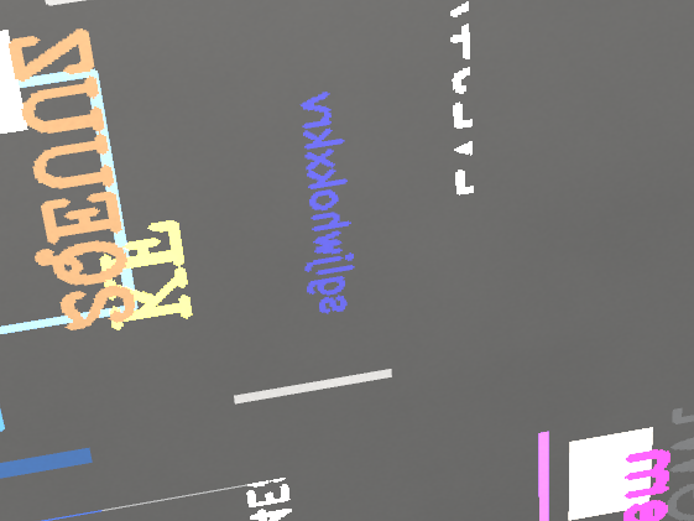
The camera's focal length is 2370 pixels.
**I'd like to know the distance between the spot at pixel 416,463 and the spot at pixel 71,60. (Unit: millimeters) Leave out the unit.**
98

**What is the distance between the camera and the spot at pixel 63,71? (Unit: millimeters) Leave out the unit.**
301

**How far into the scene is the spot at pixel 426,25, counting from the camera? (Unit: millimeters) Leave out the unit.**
306

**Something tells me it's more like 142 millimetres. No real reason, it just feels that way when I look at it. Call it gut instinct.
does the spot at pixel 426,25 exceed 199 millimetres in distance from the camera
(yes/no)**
Yes.

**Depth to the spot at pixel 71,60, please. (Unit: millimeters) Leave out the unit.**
300

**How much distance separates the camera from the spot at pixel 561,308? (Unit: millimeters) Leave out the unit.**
348

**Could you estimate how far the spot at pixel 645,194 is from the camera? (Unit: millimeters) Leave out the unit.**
335

